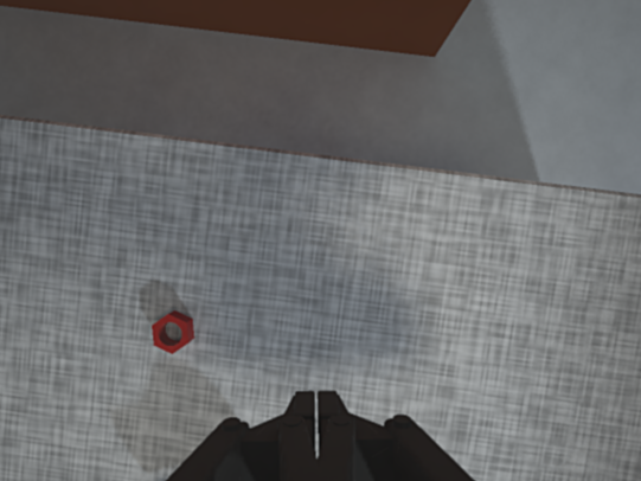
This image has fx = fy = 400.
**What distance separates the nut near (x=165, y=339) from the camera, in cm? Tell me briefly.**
18.3 cm from the camera.

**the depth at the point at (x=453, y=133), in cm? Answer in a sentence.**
The camera is 87.4 cm from the point at (x=453, y=133).

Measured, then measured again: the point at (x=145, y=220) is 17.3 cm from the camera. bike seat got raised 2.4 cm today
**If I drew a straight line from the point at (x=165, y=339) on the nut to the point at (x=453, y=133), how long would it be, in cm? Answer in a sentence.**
It comes to 77.1 cm.

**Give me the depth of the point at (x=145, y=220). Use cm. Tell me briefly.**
Depth: 17.3 cm.

